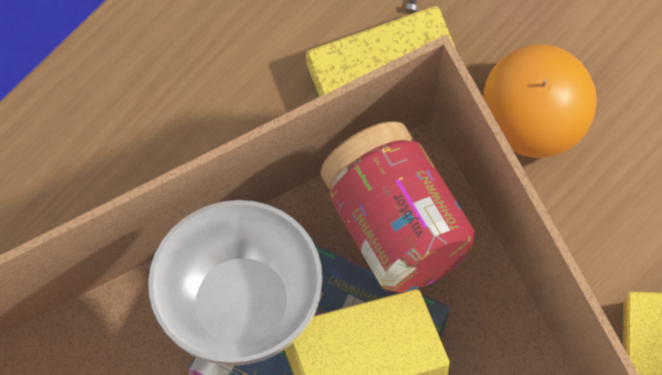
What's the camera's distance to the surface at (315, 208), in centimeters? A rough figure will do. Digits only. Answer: 181
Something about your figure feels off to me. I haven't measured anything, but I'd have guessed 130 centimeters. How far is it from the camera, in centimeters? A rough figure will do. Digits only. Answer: 181
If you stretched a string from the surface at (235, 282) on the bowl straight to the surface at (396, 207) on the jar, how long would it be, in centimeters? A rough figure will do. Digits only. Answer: 12
